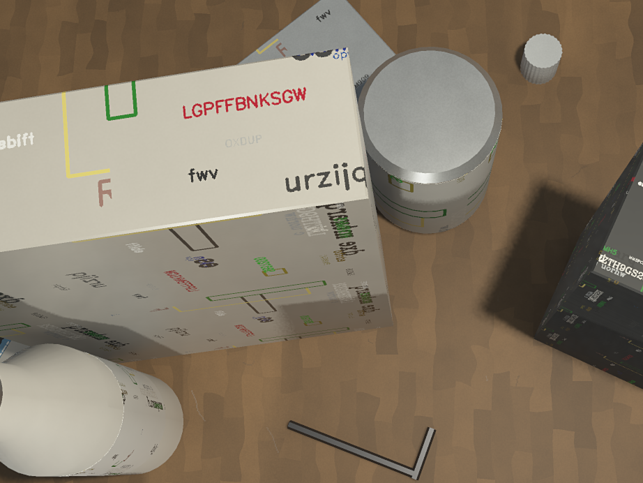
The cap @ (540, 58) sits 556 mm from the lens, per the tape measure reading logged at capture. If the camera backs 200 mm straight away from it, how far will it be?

It works out to 756 mm.

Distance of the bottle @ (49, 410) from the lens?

The camera is 385 mm from the bottle @ (49, 410).

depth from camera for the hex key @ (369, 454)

That's 530 mm.

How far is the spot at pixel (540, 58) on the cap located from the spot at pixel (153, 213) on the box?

Straight line: 334 mm.

